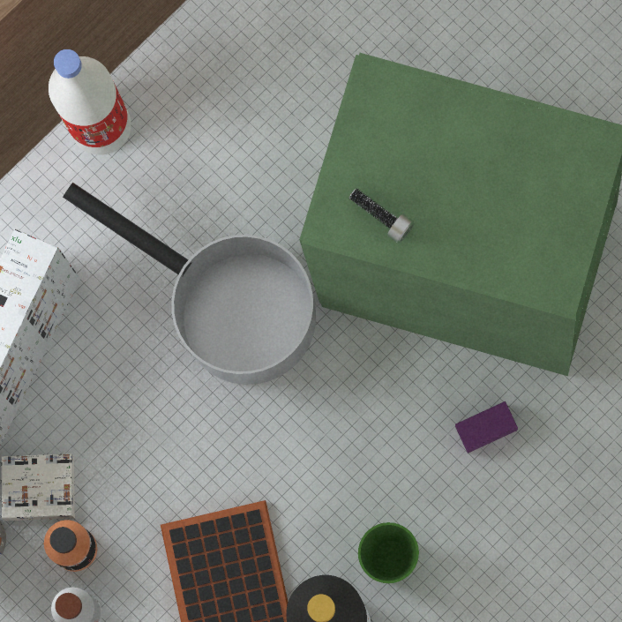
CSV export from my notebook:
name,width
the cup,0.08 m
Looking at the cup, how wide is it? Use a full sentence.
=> In reality, the cup is 0.08 m wide.
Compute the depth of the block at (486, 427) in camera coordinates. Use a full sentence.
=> The camera sees the block at (486, 427) at a depth of 4.07 m.
